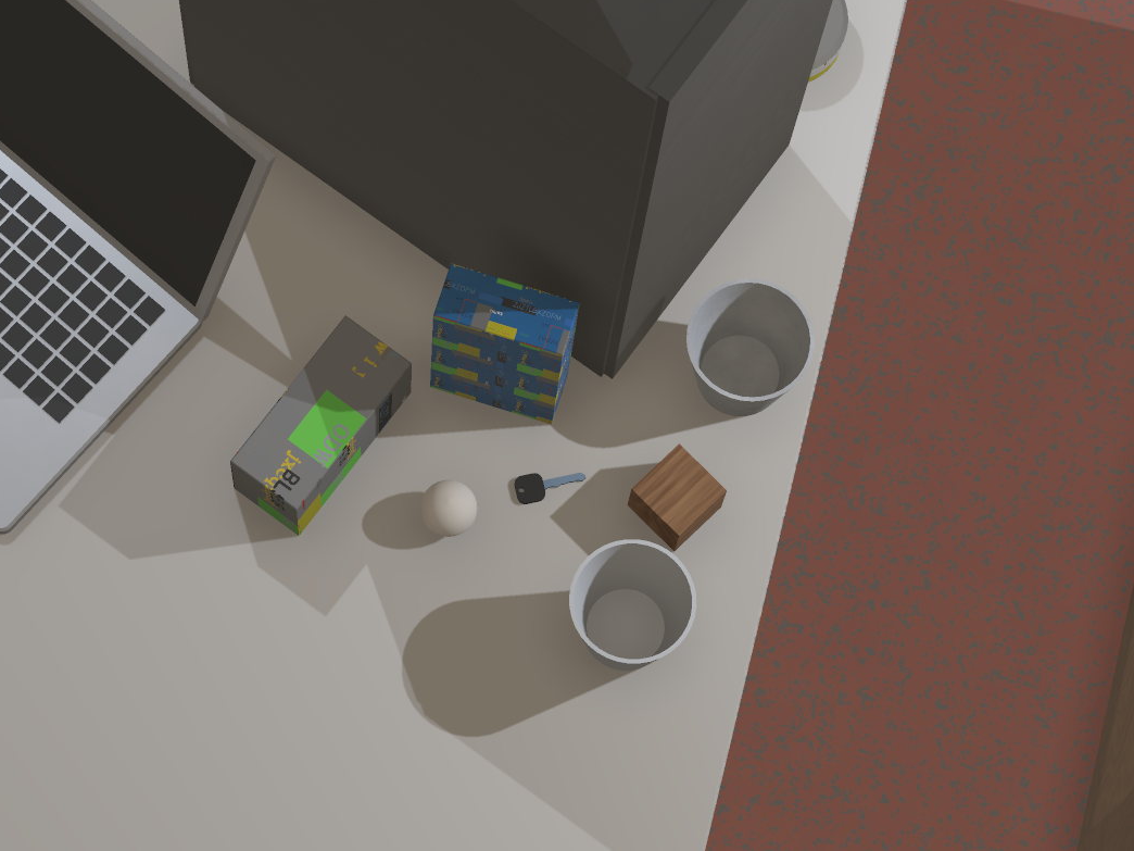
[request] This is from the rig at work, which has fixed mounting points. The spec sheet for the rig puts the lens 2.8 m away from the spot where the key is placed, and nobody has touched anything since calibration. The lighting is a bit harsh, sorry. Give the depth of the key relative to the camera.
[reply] 2.8 m from the camera.
